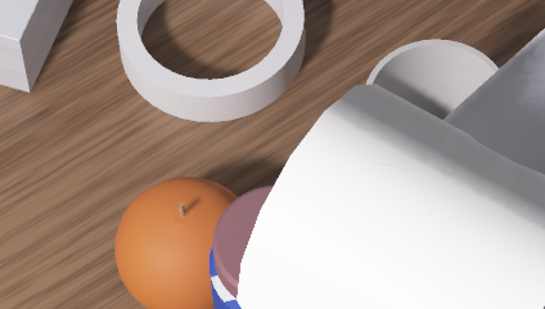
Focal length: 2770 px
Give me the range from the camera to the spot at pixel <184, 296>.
about 132.5 cm
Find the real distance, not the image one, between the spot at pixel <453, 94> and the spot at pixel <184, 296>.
about 17 cm
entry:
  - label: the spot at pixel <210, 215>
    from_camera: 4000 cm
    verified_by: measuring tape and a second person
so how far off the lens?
4000 cm can't be right. It looks like about 132.6 cm.
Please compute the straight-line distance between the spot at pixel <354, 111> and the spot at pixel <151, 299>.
about 51 cm
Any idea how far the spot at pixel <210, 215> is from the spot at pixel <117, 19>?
about 15.4 cm
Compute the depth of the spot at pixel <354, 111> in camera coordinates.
about 83.7 cm
